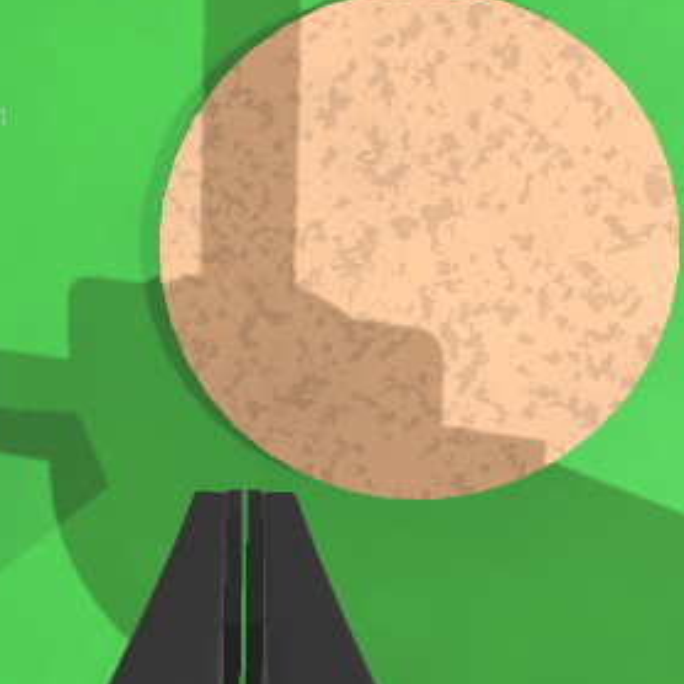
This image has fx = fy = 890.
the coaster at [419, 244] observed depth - 0.158 m
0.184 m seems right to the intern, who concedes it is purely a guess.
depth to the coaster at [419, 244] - 0.158 m
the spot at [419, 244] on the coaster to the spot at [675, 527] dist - 0.066 m
